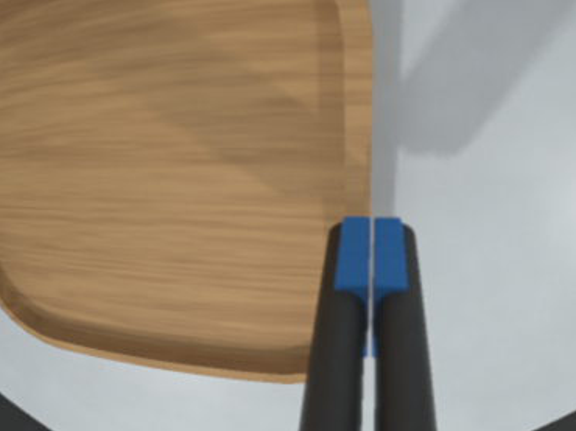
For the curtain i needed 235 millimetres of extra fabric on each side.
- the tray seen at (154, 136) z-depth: 136 millimetres
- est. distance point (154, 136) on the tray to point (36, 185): 69 millimetres
